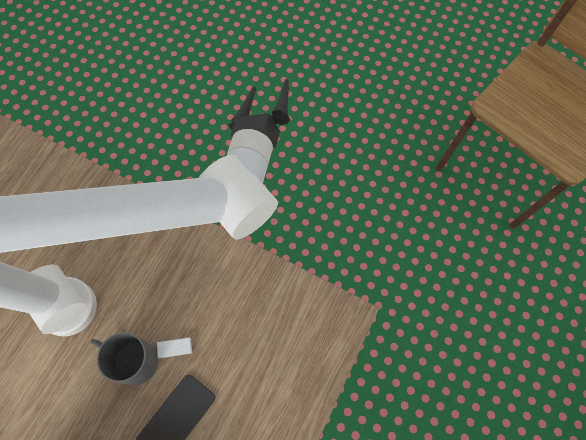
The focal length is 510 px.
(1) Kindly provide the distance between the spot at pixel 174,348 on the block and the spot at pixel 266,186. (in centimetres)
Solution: 119.6 cm
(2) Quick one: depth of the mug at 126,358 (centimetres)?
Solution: 101.2 cm
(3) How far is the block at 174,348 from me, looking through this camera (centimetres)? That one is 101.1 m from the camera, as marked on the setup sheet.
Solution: Roughly 101.1 cm. The 101.1 m figure must have the wrong number or unit.
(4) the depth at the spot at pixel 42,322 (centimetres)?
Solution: 91.2 cm
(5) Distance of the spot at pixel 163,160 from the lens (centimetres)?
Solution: 216.1 cm
